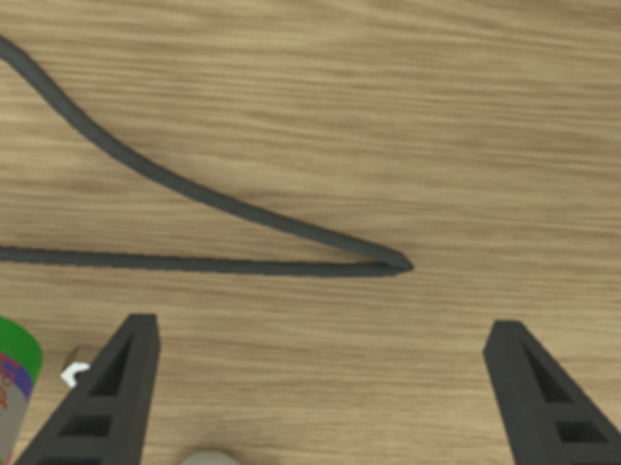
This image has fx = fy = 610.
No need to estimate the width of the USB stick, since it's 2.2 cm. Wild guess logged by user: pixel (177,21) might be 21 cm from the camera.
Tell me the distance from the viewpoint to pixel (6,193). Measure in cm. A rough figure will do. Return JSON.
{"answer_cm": 20}

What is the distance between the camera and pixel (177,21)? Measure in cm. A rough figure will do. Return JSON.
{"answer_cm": 17}

